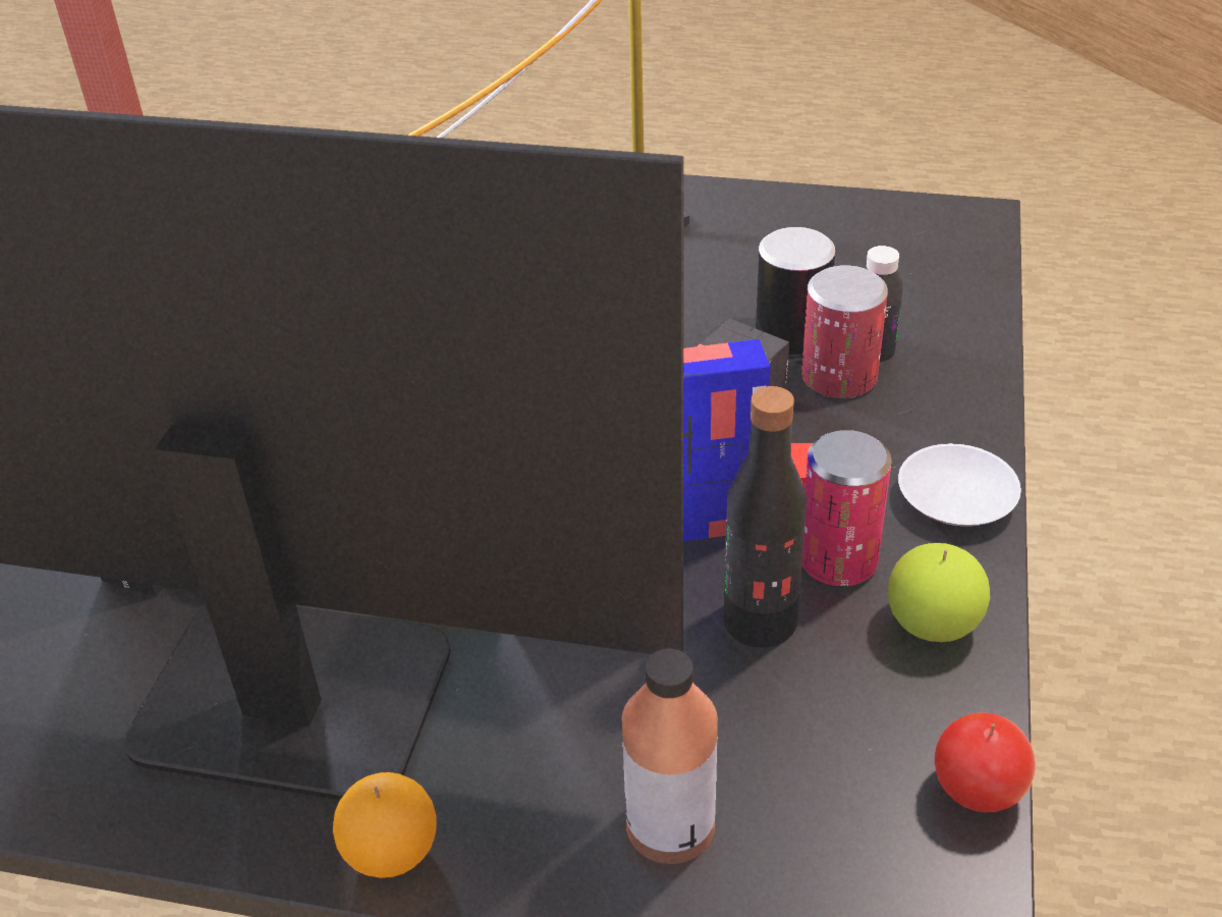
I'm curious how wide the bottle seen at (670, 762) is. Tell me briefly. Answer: The bottle seen at (670, 762): about 6cm.
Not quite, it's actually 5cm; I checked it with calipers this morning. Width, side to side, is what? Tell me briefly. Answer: No need to estimate: it's 5cm.
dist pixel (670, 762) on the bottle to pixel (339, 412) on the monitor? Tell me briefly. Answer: 25cm
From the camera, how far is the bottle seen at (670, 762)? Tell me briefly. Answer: It's 73cm away.
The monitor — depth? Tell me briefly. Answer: That's 72cm.
